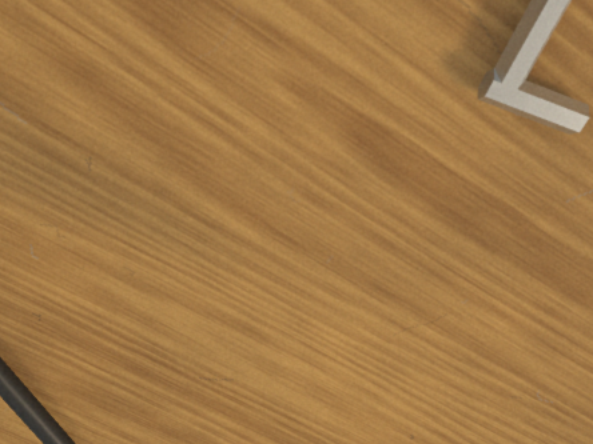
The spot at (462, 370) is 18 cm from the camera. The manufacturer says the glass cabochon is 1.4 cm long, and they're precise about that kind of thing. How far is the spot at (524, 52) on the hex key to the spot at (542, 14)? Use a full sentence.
From the spot at (524, 52) on the hex key to the spot at (542, 14) it is 0.8 cm.

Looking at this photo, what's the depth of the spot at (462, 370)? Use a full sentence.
The spot at (462, 370) sits 18 cm from the camera.

